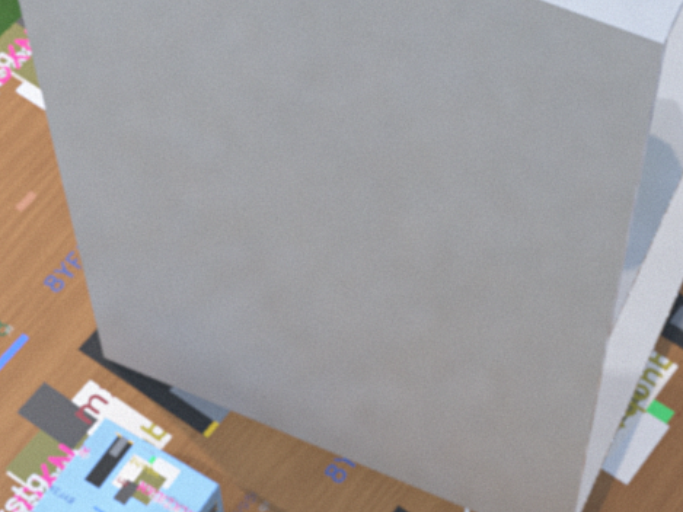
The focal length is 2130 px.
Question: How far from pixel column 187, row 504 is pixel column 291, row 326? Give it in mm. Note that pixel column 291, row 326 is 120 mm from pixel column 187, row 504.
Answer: 120

